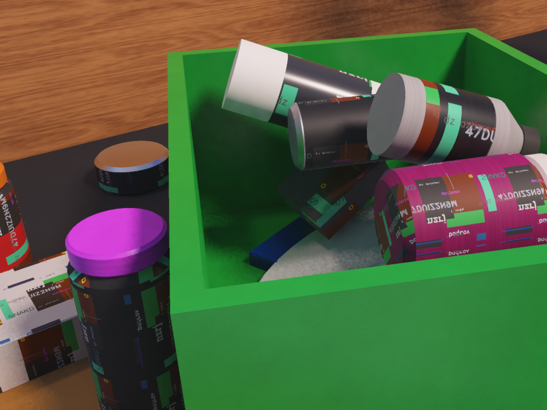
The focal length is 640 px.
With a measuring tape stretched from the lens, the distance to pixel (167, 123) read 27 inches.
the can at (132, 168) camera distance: 21 inches
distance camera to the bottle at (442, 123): 12 inches
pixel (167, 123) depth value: 27 inches
